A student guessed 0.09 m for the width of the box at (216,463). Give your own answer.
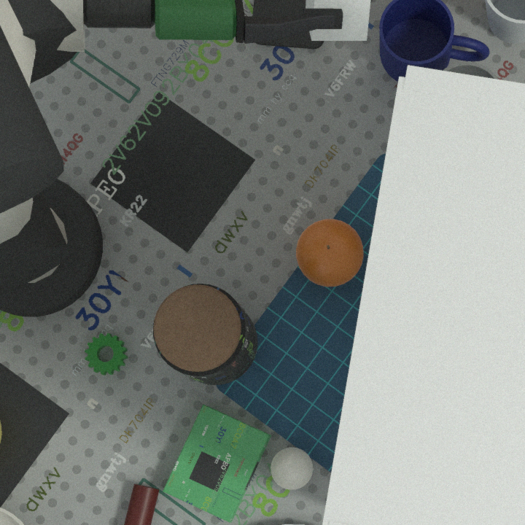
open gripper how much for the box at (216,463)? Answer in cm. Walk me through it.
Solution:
Depth ≈ 140.8 cm
Edges: (183, 447), (250, 479)
Span in the image = √((250 - 183)² + (479 - 447)²) = 74 px
Focal length ≈ 1500 px
True span = depth × span in the image / focal length = 140.8 × 74 / 1500 = 6.9 cm
